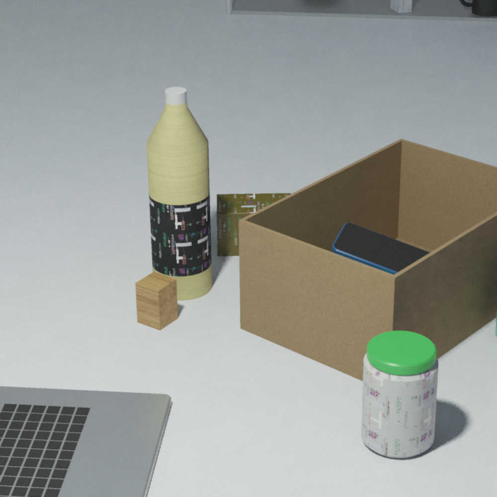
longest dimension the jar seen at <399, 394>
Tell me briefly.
My estimate is 0.15 metres.
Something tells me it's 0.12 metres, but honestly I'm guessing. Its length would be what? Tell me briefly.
I make the jar seen at <399, 394> about 0.15 metres.
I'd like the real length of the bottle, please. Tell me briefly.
It's 0.32 metres long.
